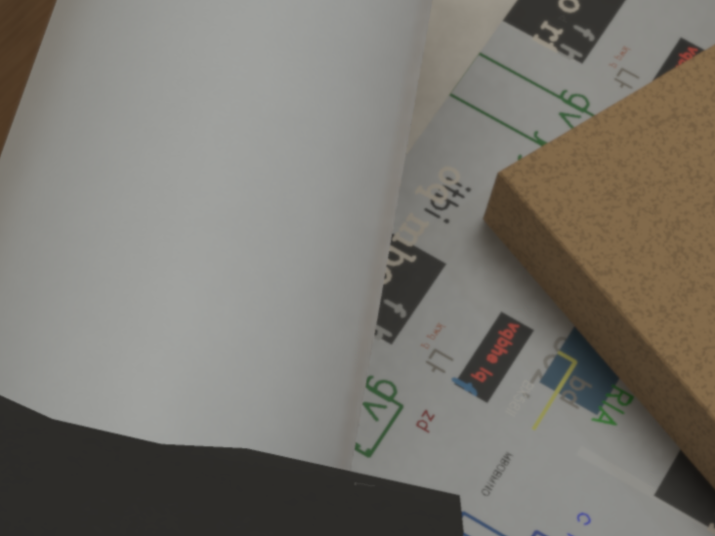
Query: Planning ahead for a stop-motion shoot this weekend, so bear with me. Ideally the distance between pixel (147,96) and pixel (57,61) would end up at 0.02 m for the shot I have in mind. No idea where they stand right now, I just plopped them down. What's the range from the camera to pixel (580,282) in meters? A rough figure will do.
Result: I'd say 0.84 m.
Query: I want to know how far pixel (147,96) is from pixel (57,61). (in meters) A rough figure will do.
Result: My estimate is 0.03 m.
